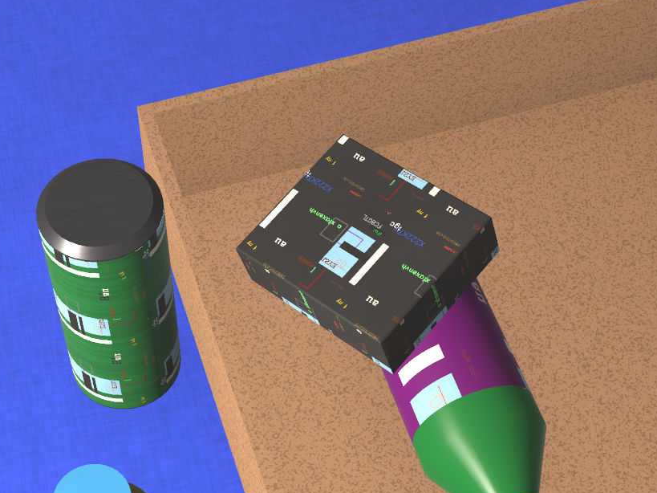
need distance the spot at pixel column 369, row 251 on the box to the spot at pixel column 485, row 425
Close to 91mm.

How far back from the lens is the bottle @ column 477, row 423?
The camera is 610mm from the bottle @ column 477, row 423.

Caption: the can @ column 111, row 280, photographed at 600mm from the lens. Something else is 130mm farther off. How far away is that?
That comes to 730mm.

